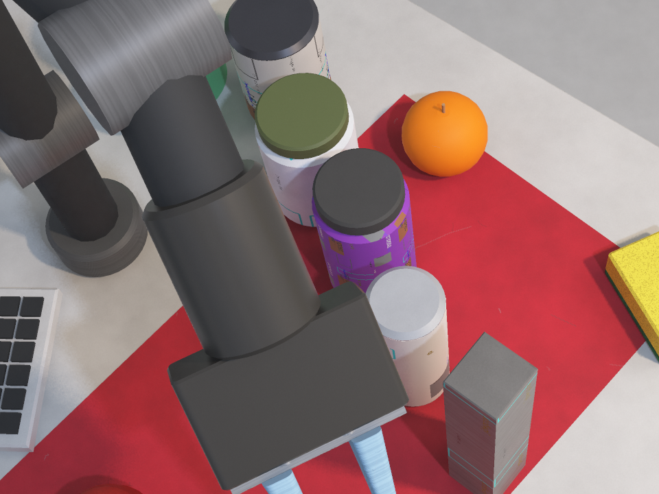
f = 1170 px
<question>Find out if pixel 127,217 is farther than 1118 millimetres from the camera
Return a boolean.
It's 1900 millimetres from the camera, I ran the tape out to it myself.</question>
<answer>True.</answer>
